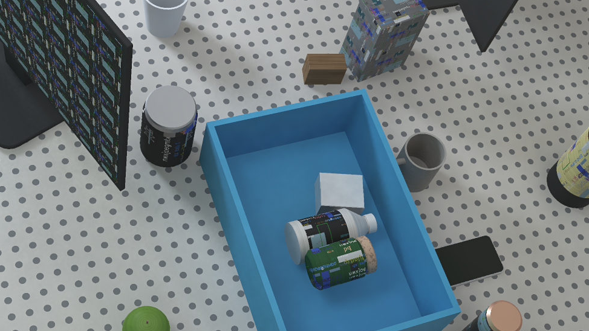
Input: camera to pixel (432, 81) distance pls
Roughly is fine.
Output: around 1.7 m
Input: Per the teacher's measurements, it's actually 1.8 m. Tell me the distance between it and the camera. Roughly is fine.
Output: 1.8 m
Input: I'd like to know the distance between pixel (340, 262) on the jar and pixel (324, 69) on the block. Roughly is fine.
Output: around 0.4 m
